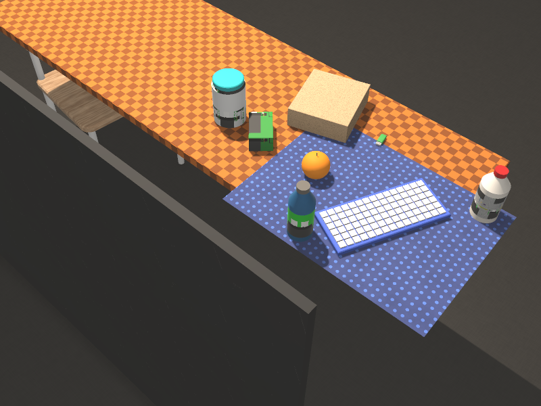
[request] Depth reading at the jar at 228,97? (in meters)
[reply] 1.6
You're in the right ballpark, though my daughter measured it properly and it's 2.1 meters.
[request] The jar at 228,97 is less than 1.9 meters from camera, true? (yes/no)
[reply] no
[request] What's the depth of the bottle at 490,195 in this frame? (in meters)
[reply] 1.8
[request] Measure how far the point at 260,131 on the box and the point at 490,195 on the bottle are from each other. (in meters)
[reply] 0.8
